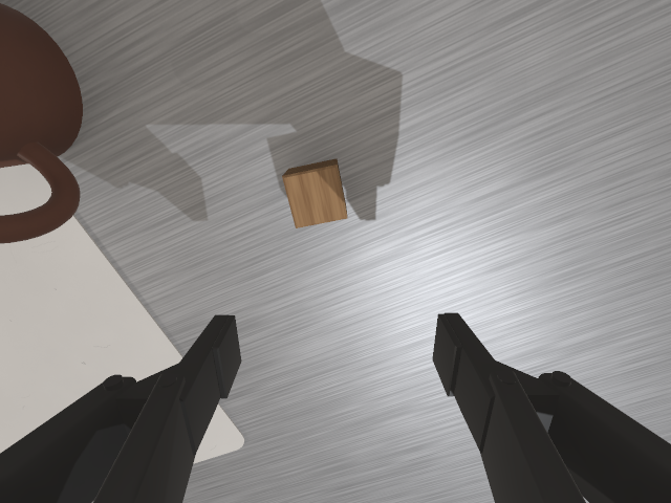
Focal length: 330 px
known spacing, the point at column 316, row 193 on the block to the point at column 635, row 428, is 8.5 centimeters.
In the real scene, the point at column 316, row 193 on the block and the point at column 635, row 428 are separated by 8.5 centimeters, point to point.
